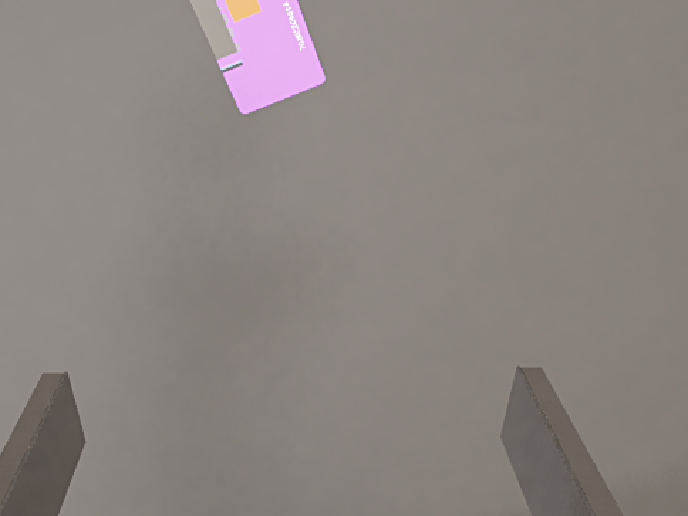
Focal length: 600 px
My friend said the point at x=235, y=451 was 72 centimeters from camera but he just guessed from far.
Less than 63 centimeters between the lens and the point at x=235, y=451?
yes
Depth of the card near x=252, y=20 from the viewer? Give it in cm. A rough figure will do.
33 centimeters.
